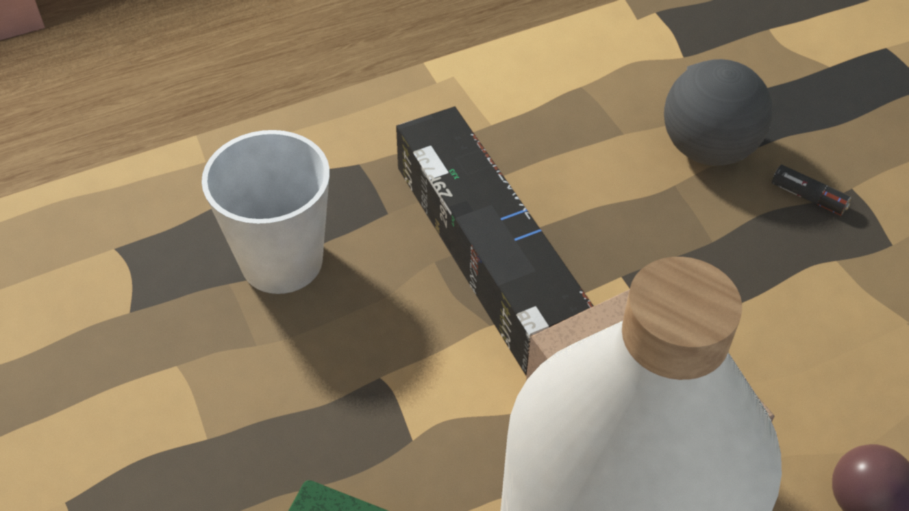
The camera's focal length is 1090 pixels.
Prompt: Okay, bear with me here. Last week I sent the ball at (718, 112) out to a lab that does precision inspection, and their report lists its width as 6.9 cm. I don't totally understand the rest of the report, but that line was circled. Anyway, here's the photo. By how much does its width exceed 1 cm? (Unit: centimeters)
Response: 5.9 cm

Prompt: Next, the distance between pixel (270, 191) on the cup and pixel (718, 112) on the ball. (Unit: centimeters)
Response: 28.8 cm

